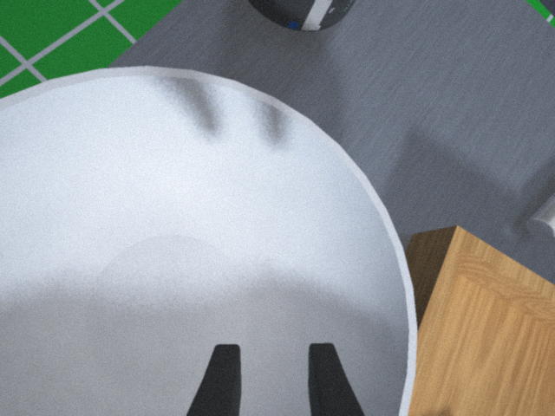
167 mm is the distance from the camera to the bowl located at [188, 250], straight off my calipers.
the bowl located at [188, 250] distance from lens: 167 mm
